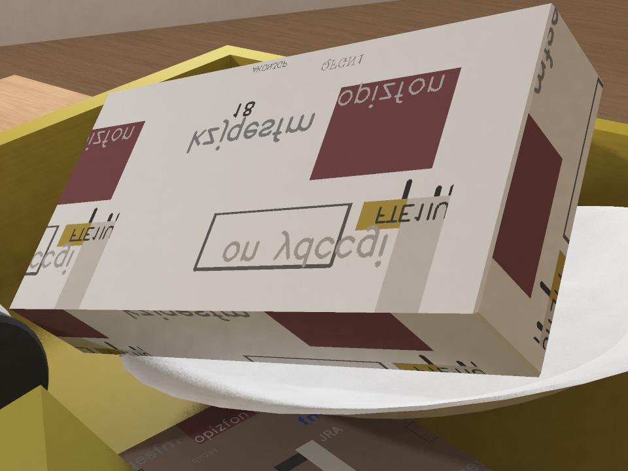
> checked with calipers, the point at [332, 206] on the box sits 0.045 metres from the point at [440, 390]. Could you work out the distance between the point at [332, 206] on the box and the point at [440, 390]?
0.045 metres.
